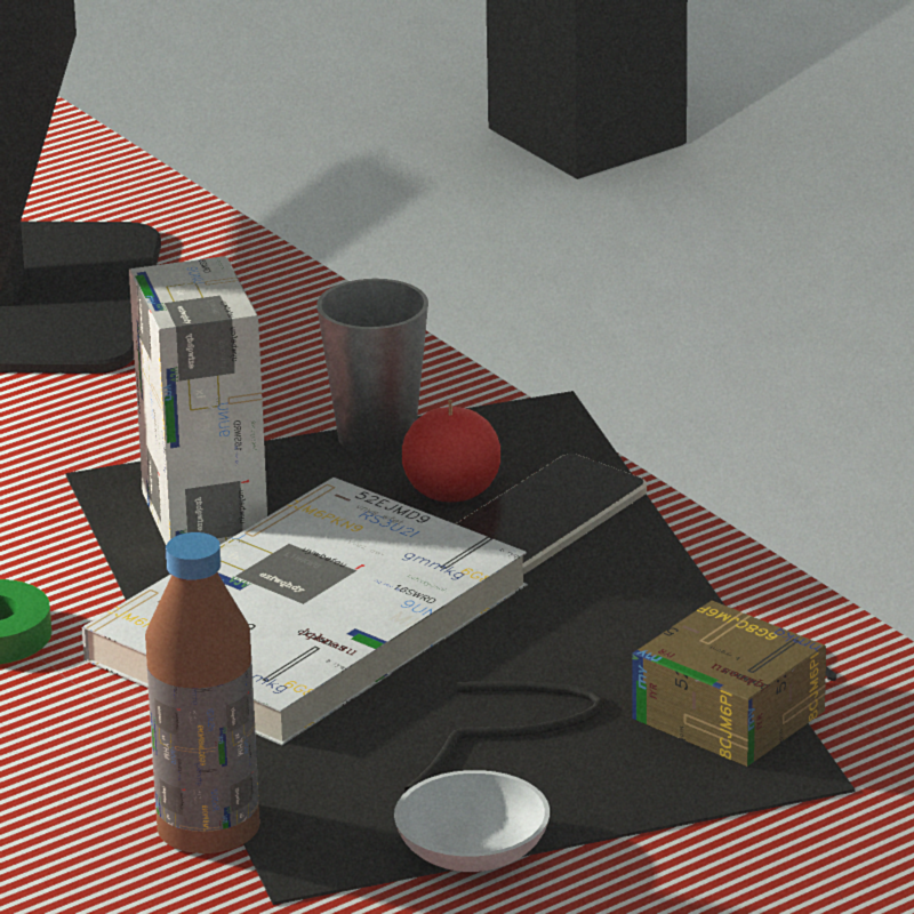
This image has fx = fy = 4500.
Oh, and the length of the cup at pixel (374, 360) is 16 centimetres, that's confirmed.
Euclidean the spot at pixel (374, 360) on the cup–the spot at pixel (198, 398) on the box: 22 centimetres
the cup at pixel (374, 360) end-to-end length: 16 centimetres
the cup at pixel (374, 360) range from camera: 404 centimetres
